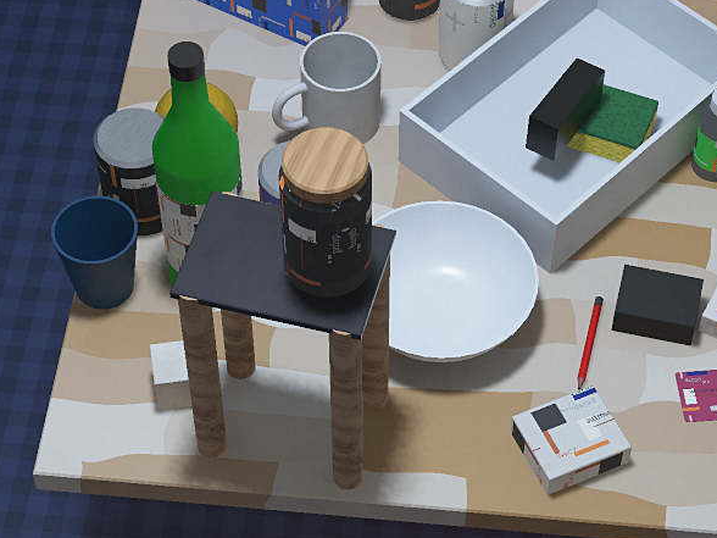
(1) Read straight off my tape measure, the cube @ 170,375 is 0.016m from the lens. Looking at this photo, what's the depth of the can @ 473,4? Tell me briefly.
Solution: 1.94m.
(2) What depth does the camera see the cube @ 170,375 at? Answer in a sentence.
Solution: It looks closer to 1.76m, so I'd double-check that 0.016m.
